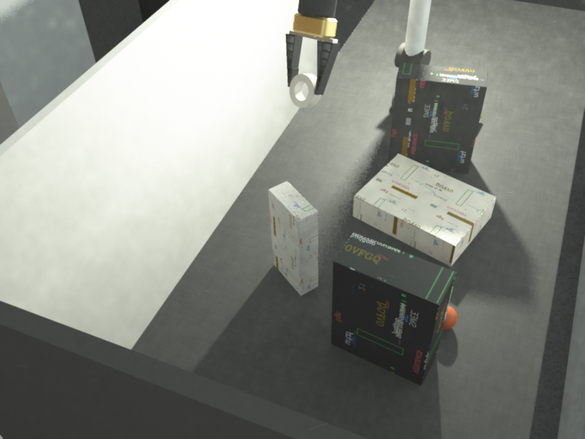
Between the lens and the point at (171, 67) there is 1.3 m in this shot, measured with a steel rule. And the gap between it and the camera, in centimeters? 130
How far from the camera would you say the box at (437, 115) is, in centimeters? 116.2
